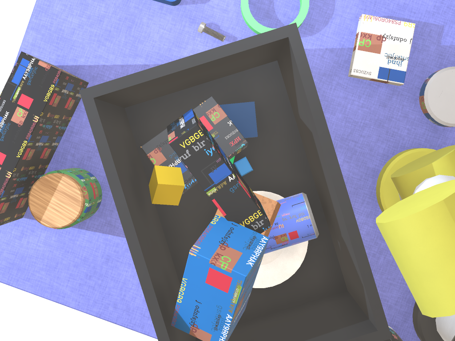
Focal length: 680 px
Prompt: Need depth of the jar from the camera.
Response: about 89.3 centimetres

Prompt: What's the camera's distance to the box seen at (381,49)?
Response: about 96.8 centimetres

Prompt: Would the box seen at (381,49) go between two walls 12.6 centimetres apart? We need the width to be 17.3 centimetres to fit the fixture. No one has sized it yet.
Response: yes

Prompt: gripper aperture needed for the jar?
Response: about 7.7 centimetres

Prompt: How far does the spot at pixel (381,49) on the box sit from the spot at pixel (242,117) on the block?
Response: about 22.1 centimetres

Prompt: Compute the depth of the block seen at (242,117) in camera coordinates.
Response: about 94.9 centimetres

